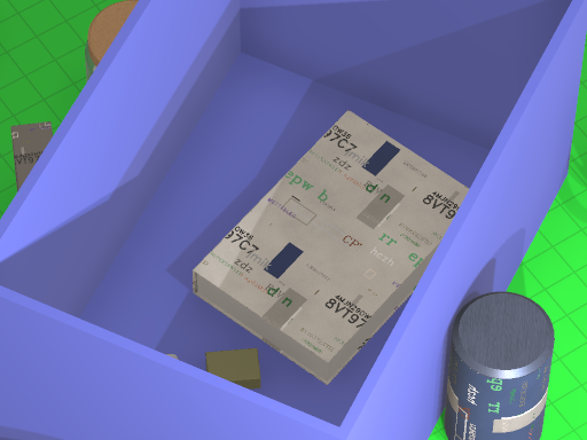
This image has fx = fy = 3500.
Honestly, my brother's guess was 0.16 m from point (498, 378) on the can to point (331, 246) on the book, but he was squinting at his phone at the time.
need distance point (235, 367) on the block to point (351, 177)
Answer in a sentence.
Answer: That's roughly 0.17 m.
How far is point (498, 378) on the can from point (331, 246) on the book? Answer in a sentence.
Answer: My estimate is 0.2 m.
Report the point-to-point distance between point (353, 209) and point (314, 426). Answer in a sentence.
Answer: That's roughly 0.34 m.
